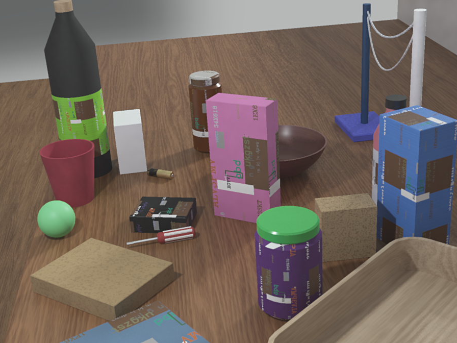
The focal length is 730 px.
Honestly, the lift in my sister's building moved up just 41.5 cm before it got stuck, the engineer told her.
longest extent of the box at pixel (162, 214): 10.1 cm
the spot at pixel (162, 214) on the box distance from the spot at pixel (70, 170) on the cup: 18.4 cm
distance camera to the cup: 117.7 cm
